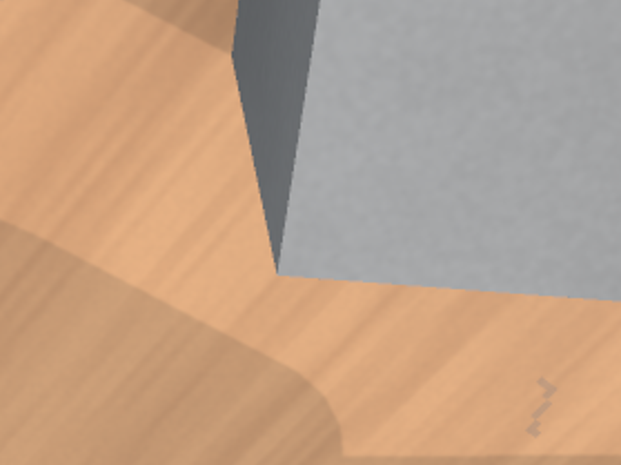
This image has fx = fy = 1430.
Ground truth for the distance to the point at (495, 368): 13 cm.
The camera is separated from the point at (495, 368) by 13 cm.
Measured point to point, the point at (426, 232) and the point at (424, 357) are 5 cm apart.
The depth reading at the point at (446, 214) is 8 cm.
